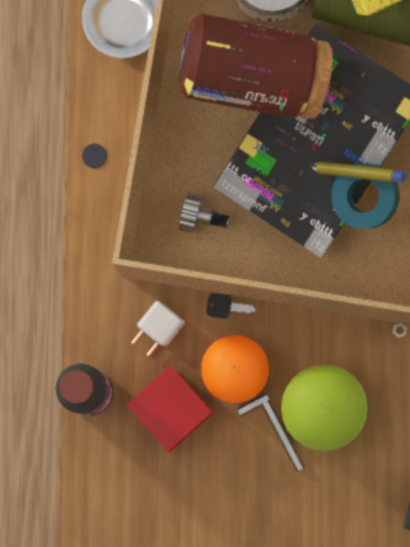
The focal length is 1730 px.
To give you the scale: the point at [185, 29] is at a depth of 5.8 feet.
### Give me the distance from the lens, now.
5.8 feet

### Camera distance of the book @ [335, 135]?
5.5 feet

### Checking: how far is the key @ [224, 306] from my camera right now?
5.7 feet

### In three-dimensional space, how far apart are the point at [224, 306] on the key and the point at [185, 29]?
0.9 feet

